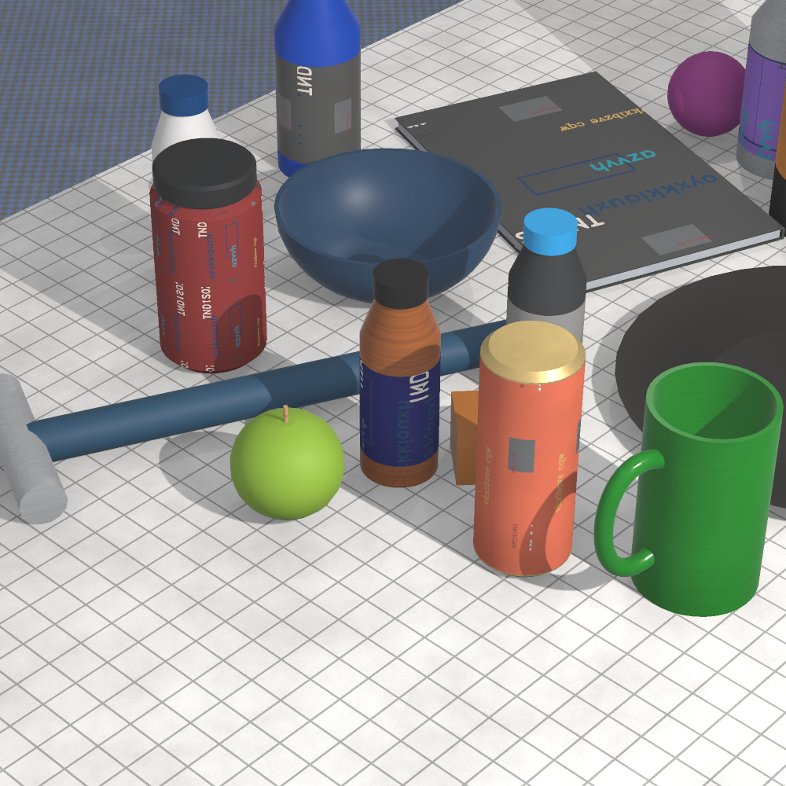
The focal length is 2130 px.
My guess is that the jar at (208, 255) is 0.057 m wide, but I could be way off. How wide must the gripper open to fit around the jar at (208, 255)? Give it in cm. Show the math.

Depth ~ 124.1 cm
Opposite edges: (154, 259), (263, 251)
Span in pixels = sqrt((263 - 154)**2 + (259 - 251)**2) = 109 px
Actual span = depth * span in pixels / focal length = 124.1 * 109 / 2130 = 6.4 cm
